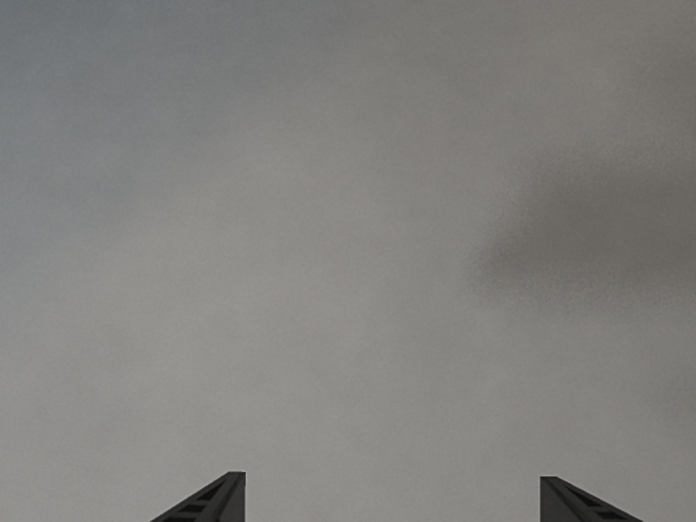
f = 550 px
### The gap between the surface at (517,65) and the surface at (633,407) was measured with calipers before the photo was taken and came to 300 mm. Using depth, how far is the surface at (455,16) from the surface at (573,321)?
312 mm

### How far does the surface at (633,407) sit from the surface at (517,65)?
300 mm

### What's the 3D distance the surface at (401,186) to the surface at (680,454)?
245 mm

